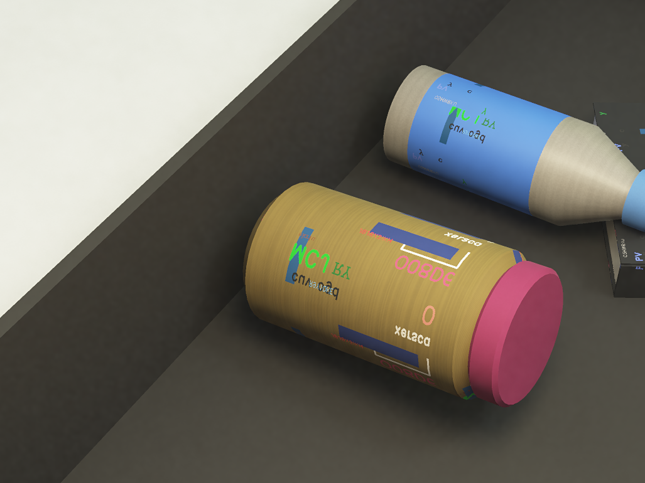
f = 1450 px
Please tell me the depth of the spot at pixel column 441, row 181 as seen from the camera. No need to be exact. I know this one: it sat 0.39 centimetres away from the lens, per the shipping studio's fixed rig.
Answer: That 0.39 centimetres doesn't fit this picture. I'd estimate 80 centimetres.
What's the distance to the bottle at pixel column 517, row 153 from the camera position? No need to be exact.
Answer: About 74 centimetres
